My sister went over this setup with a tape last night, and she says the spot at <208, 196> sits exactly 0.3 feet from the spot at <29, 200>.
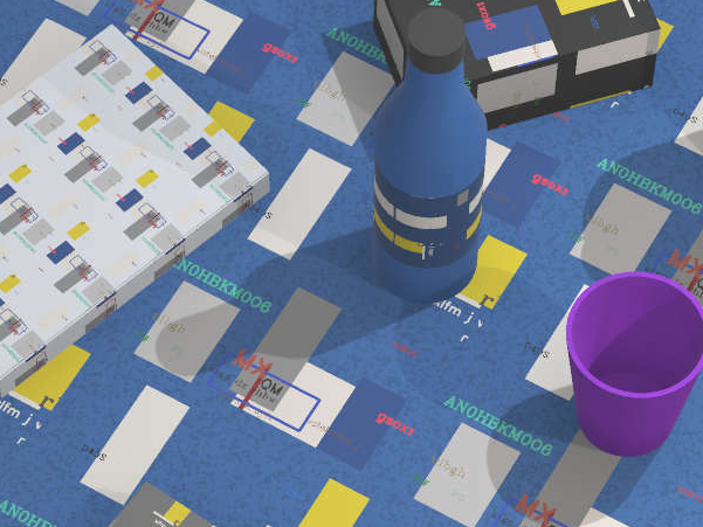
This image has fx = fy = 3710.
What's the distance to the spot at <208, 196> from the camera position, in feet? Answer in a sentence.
The camera is separated from the spot at <208, 196> by 6.2 feet.
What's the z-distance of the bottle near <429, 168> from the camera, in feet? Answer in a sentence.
The bottle near <429, 168> is at a depth of 5.8 feet.
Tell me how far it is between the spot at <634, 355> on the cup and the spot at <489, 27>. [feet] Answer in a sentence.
The 3D distance between the spot at <634, 355> on the cup and the spot at <489, 27> comes to 0.6 feet.
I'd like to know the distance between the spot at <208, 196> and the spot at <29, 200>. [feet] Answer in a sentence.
A straight line from the spot at <208, 196> to the spot at <29, 200> would be 0.3 feet long.
